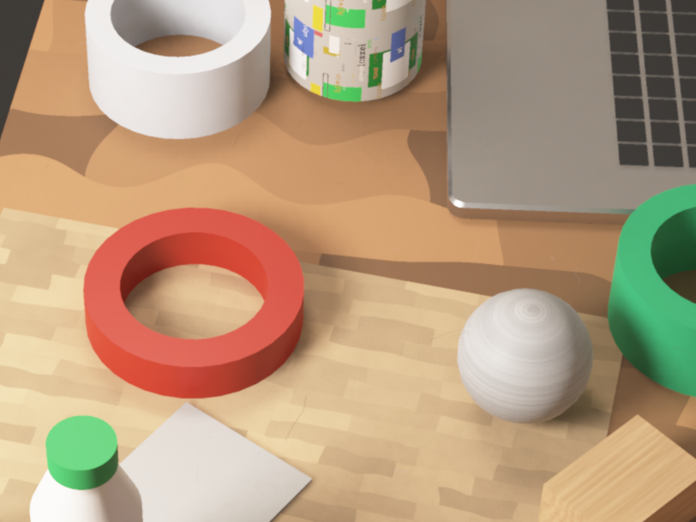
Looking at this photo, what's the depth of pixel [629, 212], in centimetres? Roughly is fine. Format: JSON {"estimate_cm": 128}
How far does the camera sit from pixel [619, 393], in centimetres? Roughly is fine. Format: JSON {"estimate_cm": 120}
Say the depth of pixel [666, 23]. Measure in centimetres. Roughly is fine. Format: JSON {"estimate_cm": 139}
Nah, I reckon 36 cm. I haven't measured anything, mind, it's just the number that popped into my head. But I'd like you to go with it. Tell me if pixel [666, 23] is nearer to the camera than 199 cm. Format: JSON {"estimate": true}
